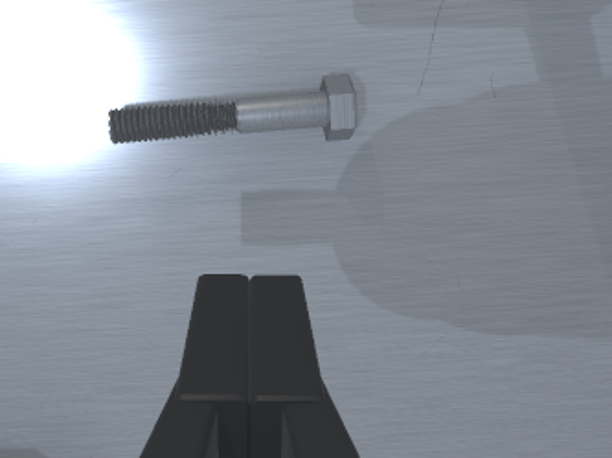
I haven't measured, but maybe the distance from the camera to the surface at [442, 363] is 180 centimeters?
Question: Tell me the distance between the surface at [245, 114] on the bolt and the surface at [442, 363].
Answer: 10.4 centimeters

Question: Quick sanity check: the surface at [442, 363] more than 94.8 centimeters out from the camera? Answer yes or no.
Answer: No

